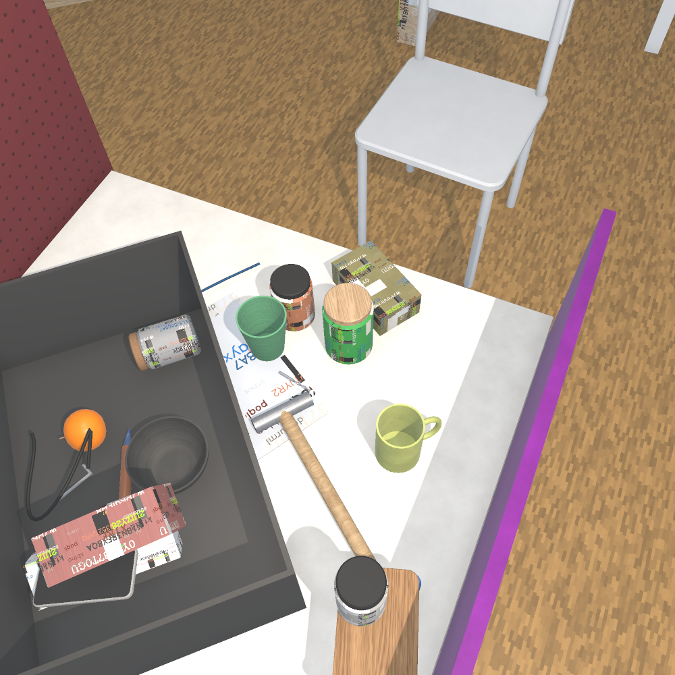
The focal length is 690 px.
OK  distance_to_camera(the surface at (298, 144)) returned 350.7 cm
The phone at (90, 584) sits 130.8 cm from the camera.
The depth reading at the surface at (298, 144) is 350.7 cm.
